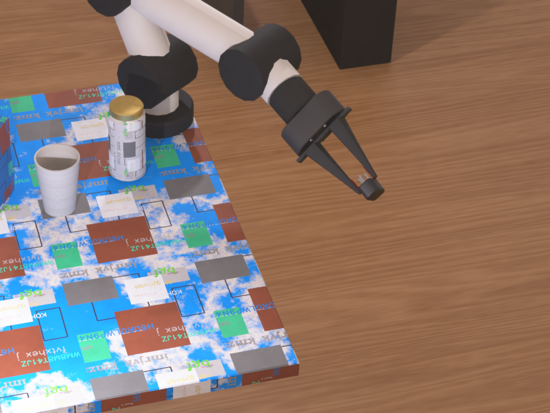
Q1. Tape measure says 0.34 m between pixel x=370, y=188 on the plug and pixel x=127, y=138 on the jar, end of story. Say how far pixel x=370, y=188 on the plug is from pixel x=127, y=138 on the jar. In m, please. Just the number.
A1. 0.34

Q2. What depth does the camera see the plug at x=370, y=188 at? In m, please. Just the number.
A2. 2.15

